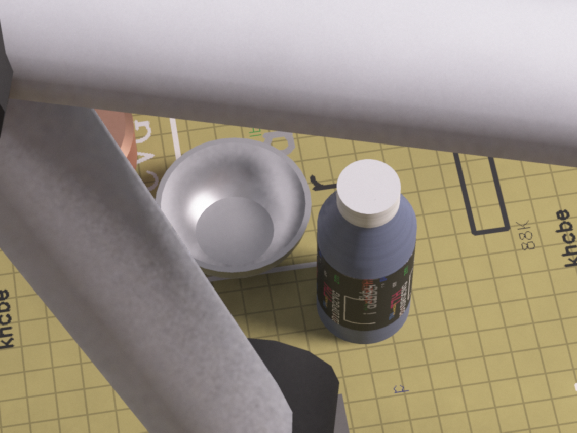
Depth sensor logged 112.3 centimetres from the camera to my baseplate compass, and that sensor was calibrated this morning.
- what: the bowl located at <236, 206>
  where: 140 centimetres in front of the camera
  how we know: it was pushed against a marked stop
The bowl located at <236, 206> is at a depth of 140 centimetres.
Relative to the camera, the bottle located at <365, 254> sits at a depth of 126.3 centimetres.
